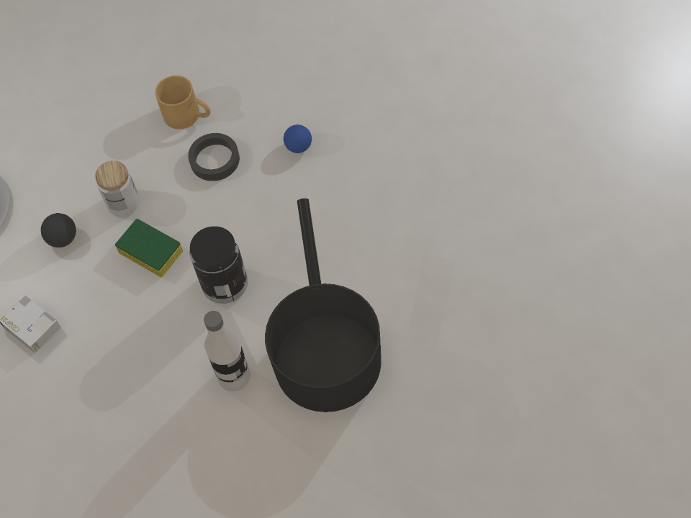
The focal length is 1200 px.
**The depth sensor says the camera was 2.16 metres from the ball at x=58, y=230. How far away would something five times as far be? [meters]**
10.8 metres

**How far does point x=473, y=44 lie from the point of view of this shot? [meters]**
roughly 2.38 metres

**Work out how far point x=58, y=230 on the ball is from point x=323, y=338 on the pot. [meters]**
roughly 0.52 metres

